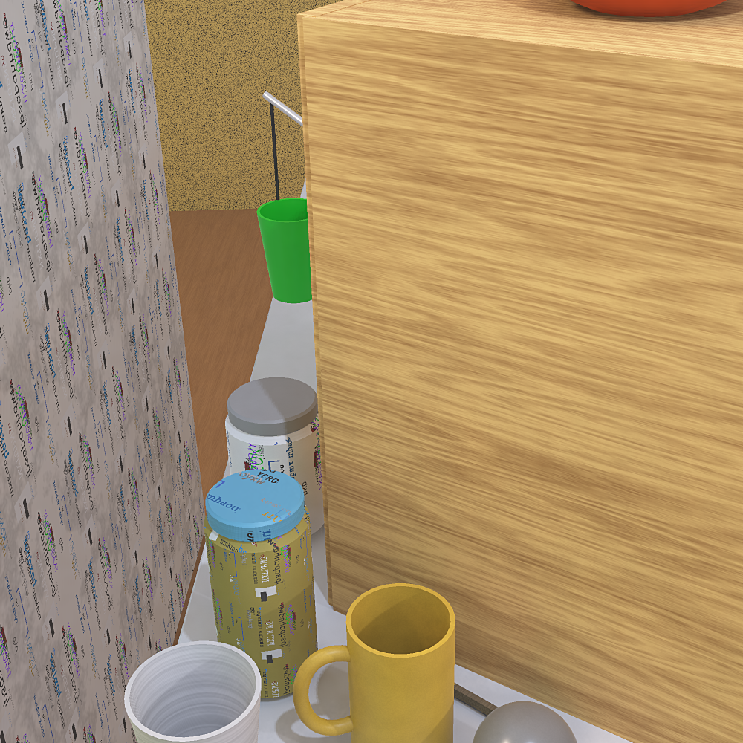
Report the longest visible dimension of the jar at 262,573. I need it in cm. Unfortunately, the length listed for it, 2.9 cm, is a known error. 16.1 cm
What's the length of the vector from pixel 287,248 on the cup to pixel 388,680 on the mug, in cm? 54.2 cm
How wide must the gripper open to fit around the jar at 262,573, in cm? 6.8 cm
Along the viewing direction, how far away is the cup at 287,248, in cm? 109.3 cm
